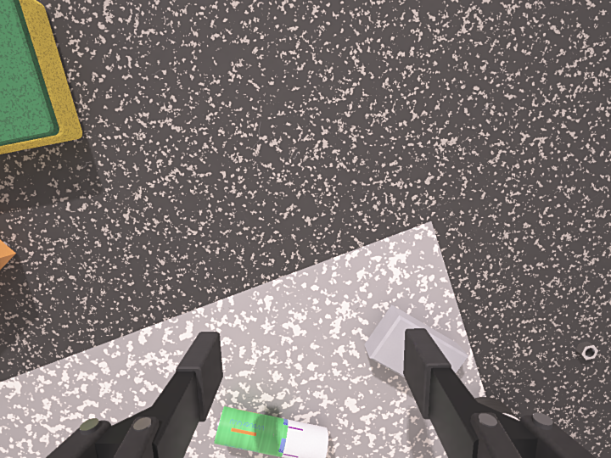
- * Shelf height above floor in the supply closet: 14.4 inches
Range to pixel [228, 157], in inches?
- 7.5 inches
